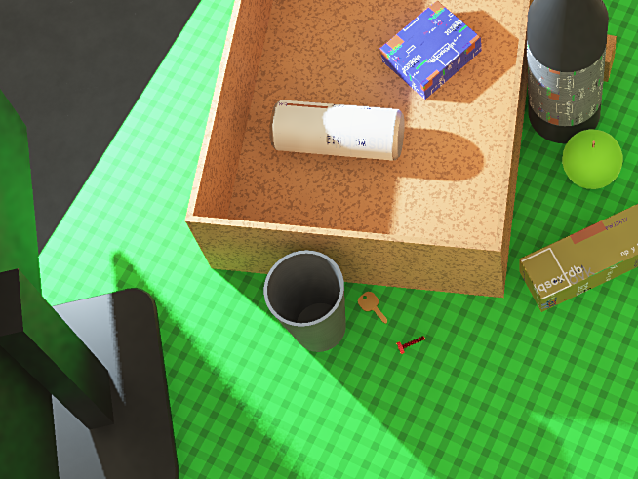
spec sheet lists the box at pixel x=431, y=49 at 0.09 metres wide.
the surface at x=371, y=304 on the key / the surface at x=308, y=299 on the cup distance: 0.06 metres.
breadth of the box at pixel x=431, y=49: 0.09 metres.
